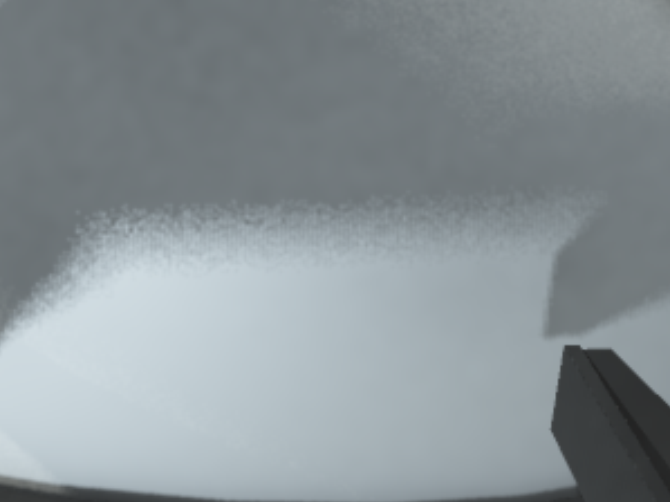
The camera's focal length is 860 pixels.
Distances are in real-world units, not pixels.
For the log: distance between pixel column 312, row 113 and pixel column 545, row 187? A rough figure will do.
4 centimeters
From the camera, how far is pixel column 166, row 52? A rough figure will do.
11 centimeters
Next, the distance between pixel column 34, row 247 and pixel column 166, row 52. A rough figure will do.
3 centimeters
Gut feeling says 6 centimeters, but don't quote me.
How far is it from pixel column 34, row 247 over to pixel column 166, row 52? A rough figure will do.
3 centimeters
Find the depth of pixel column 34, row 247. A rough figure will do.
12 centimeters
